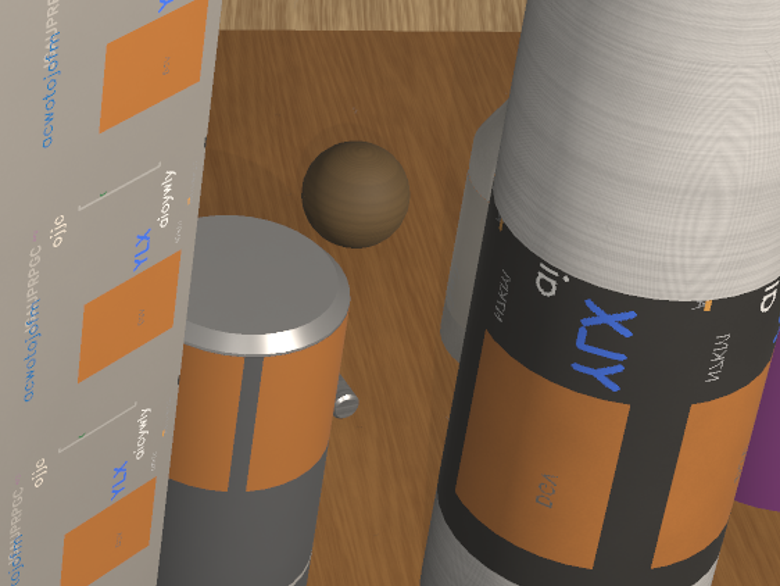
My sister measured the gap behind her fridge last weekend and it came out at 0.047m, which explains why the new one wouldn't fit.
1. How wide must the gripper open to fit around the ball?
0.039m
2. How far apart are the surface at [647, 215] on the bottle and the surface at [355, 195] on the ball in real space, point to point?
0.266m
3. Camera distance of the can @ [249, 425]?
0.818m
